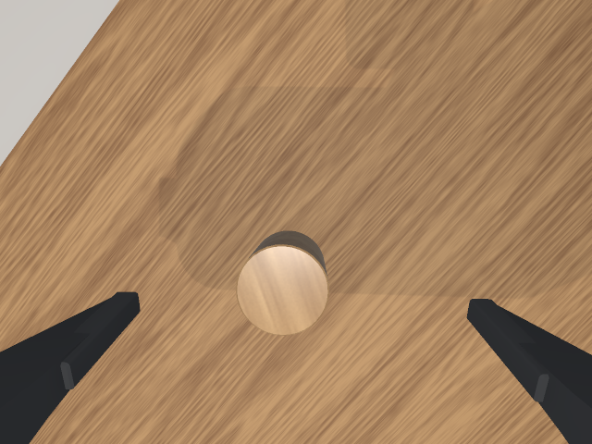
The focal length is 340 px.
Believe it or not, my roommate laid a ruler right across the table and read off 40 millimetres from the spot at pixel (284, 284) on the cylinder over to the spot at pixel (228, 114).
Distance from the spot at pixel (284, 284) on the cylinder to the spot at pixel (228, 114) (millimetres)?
40 millimetres
